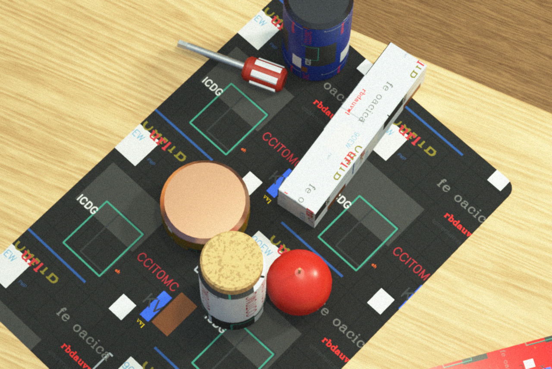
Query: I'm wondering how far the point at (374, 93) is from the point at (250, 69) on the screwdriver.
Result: 12 centimeters
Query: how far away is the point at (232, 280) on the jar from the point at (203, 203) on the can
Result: 14 centimeters
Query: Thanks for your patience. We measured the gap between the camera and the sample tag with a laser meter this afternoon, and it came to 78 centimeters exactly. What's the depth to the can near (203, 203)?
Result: 173 centimeters
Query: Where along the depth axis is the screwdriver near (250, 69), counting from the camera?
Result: 180 centimeters
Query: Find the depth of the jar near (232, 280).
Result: 162 centimeters
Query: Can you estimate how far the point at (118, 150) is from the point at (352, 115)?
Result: 23 centimeters
